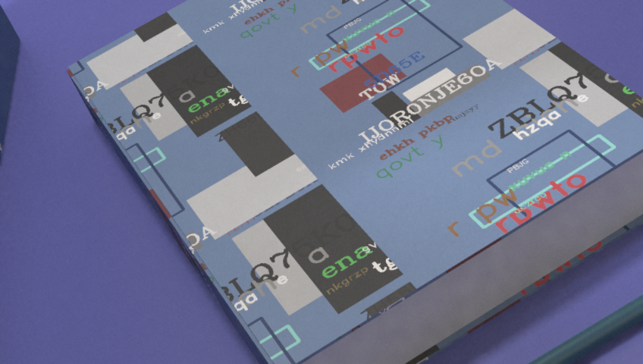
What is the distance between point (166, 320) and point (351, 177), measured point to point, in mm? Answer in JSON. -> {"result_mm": 67}
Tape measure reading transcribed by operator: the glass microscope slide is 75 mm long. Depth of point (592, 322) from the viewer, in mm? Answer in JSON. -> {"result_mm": 319}
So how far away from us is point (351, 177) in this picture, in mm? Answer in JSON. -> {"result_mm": 350}
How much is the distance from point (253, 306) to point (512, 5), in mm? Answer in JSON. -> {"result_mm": 155}
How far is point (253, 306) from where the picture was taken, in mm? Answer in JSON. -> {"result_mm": 325}
